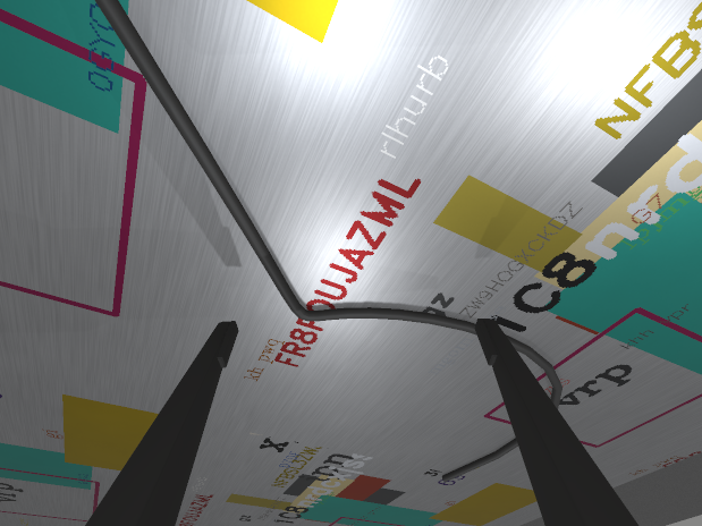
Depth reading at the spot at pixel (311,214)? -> It's roughly 5.1 inches from the lens.
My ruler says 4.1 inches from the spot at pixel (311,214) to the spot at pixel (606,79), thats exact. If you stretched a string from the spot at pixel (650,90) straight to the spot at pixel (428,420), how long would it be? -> I get 8.1 inches.
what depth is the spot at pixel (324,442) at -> Depth: 9.7 inches.
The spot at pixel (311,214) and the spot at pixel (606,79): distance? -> Straight line: 4.1 inches.
